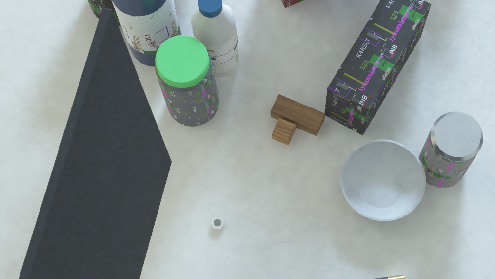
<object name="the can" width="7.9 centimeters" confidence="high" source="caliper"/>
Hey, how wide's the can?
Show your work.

Actual span ≈ 7.9 cm (as stated)
Answer: 7.9 cm
